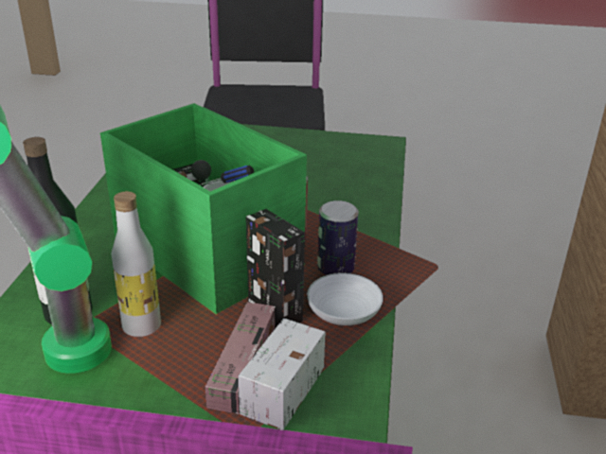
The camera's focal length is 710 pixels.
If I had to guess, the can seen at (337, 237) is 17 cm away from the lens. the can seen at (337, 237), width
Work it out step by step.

Distance: about 119.8 cm
Endpoints: (318, 237), (356, 239)
Apparent size = sqrt((356 - 318)^2 + (239 - 237)^2) = 38 px
Physical size = distance * apparent size / focal length = 119.8 * 38 / 710 = 6.4 cm
